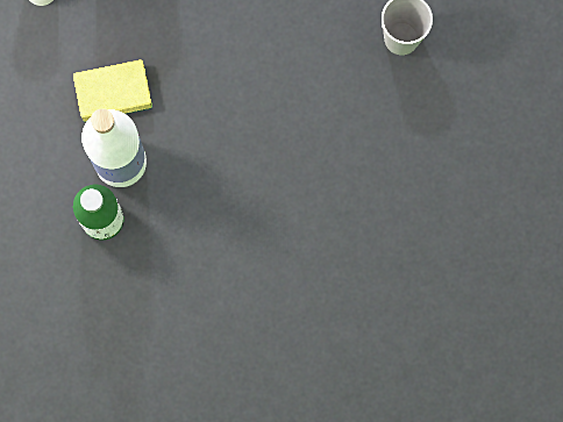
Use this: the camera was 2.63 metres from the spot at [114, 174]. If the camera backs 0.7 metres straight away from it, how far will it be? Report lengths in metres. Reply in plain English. It works out to 3.33 metres.
